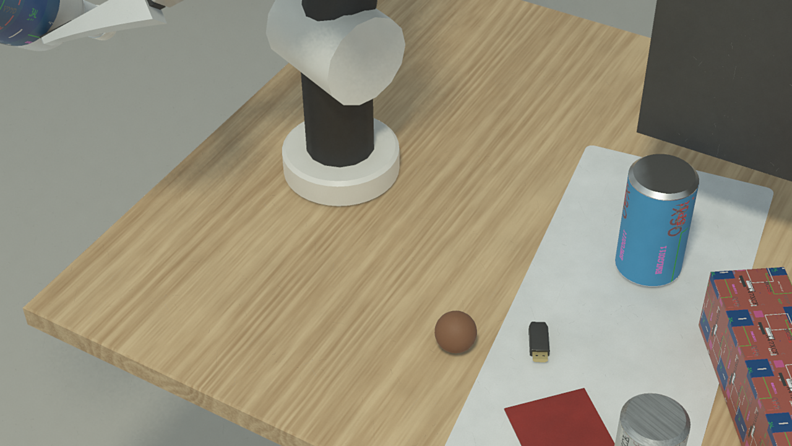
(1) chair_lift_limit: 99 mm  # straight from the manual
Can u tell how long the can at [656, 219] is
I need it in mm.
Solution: It comes to about 133 millimeters.
